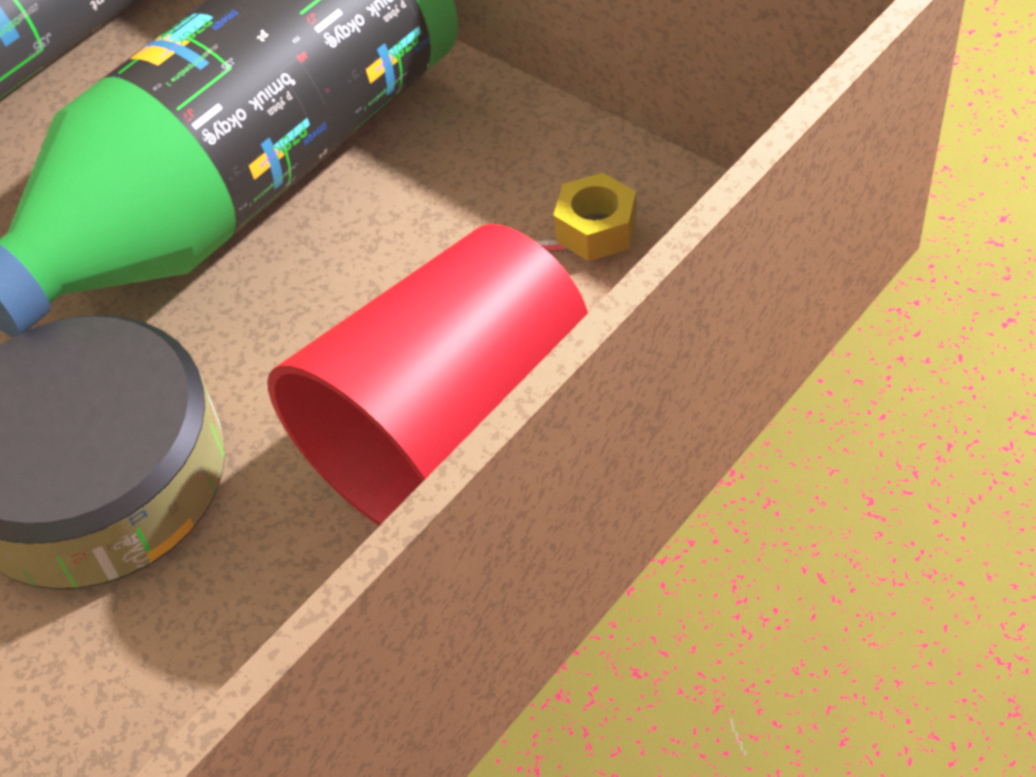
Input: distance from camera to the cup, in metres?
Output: I'd say 0.418 m.
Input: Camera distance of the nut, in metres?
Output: 0.526 m.
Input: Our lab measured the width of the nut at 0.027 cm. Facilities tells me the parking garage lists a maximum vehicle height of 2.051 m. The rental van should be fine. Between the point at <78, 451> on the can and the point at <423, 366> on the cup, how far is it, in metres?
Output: My estimate is 0.11 m.
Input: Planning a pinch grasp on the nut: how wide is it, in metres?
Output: 0.027 cm can't be right. It looks like about 0.027 m.
